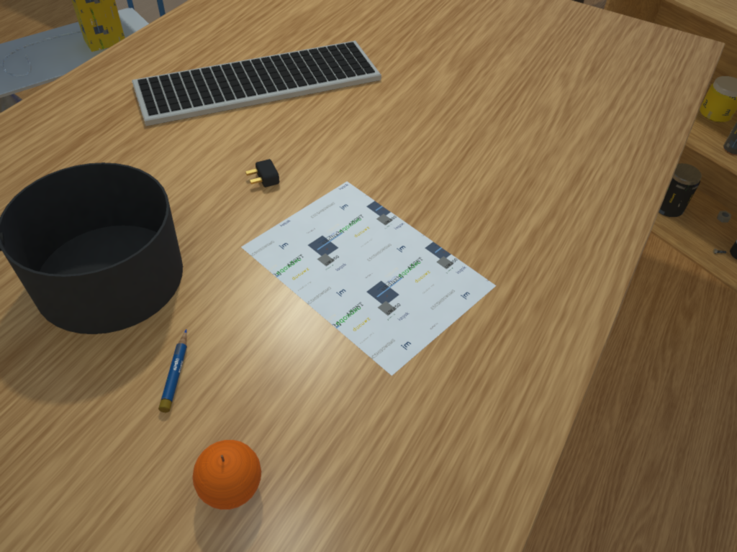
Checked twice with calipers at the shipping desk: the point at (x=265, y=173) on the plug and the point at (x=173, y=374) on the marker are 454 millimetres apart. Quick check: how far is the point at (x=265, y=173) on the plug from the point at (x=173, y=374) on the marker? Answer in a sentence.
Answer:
I get 454 millimetres.
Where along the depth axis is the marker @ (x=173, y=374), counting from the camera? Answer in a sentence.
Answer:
It's 954 millimetres away.
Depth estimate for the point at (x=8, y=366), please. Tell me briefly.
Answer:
970 millimetres.
